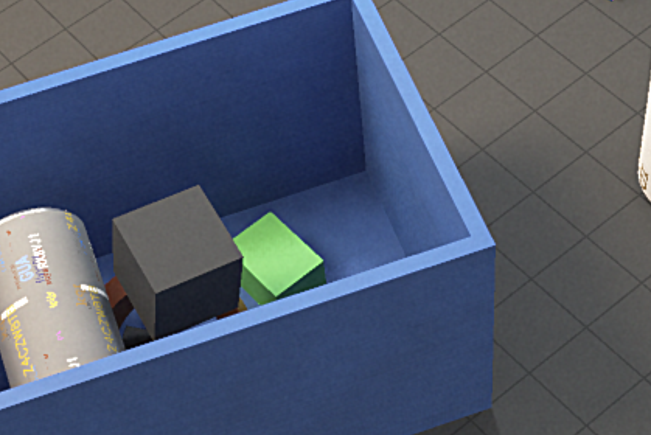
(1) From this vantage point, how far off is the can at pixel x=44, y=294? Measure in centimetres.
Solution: 86.5 cm
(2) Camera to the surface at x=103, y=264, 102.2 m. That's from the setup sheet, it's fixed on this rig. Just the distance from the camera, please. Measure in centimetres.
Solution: It looks closer to 102.2 cm, so I'd double-check that 102.2 m.
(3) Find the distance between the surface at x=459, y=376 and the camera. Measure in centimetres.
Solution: 90.3 cm
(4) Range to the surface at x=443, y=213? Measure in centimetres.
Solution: 85.9 cm
